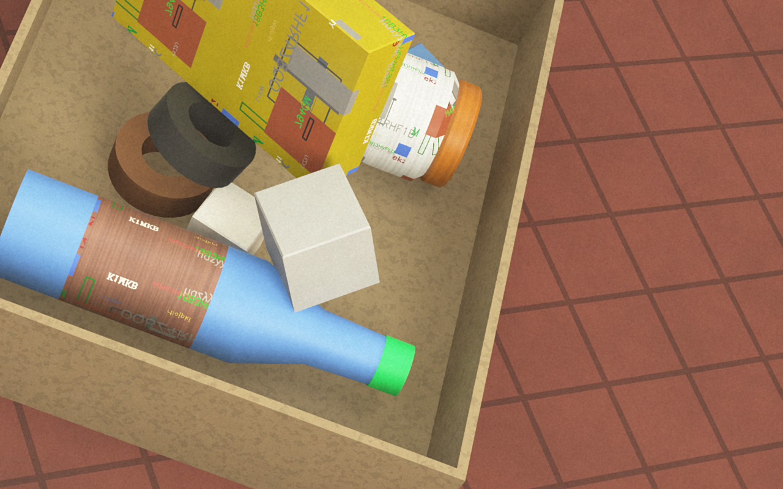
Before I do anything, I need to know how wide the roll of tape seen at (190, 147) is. 6 cm
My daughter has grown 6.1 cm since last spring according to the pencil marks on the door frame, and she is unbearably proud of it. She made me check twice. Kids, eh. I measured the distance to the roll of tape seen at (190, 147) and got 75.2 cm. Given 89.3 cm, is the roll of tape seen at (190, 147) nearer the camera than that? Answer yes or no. yes
